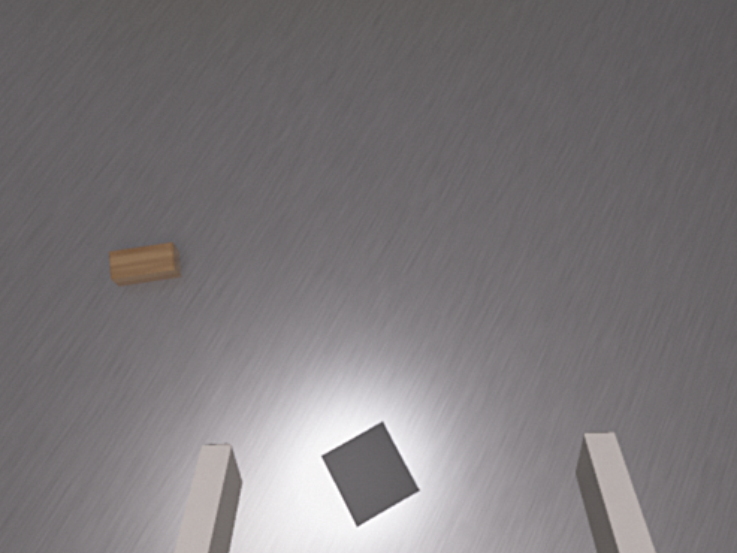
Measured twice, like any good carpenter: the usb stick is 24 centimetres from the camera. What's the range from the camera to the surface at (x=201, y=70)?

approximately 43 centimetres

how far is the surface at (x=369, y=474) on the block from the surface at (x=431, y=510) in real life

approximately 5 centimetres

